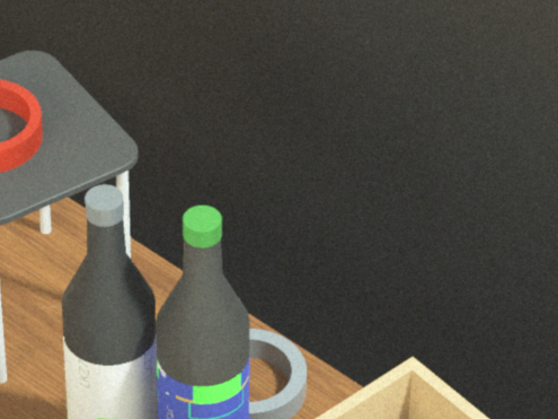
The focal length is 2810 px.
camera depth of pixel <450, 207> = 9 feet
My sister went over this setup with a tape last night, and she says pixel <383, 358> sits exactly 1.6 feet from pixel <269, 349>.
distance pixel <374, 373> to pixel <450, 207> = 1 foot
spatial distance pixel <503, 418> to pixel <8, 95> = 2.4 feet
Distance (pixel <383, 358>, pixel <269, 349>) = 1.6 feet
